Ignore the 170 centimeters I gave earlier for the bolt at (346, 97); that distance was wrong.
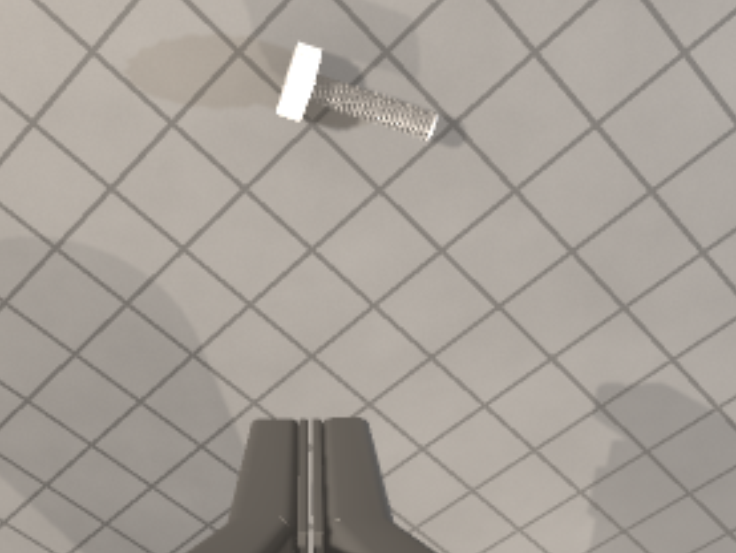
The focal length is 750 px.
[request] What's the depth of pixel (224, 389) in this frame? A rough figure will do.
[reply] approximately 25 centimeters
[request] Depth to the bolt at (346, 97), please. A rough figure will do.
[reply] approximately 20 centimeters
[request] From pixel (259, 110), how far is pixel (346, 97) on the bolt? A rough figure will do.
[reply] approximately 3 centimeters
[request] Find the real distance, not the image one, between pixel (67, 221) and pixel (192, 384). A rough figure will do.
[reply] approximately 7 centimeters
